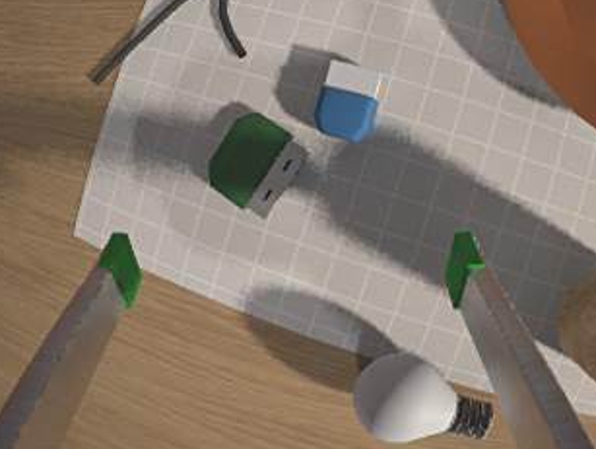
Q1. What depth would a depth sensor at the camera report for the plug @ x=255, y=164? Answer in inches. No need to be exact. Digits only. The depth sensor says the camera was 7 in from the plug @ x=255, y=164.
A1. 7

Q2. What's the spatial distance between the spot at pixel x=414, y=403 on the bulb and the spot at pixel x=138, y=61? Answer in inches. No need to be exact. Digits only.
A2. 7

